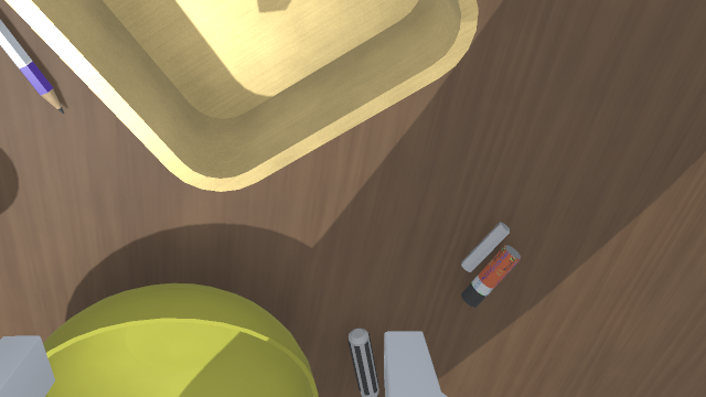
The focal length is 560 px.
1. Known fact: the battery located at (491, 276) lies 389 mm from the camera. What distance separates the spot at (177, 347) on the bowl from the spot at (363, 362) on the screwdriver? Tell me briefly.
It comes to 133 mm.
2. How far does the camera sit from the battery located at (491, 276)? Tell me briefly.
You said it's 389 mm.
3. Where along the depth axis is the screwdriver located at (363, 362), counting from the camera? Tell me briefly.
Depth: 416 mm.
